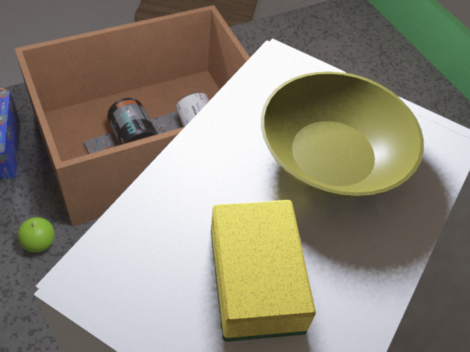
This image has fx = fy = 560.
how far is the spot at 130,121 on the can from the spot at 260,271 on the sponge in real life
0.728 m
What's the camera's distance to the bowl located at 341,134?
0.483 m
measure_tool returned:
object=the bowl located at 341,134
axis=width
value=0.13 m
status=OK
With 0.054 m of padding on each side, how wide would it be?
0.238 m
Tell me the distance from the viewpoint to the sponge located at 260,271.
0.365 m
